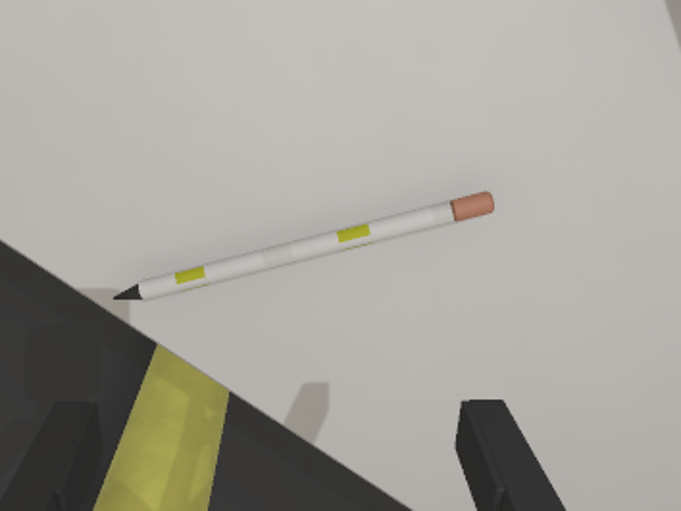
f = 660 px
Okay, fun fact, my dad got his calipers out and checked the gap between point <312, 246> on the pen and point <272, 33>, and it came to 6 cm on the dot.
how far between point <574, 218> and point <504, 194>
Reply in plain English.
Straight line: 2 cm.
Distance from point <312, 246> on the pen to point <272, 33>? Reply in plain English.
That's given as 6 cm.
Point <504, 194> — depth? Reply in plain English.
20 cm.
